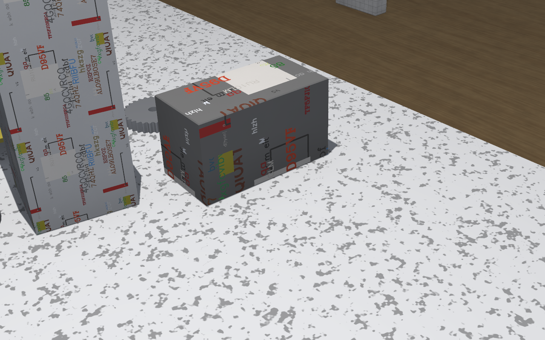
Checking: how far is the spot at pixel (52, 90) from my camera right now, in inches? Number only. 17.9
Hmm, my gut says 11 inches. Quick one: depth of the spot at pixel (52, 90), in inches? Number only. 17.9
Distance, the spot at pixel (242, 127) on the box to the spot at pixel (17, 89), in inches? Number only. 6
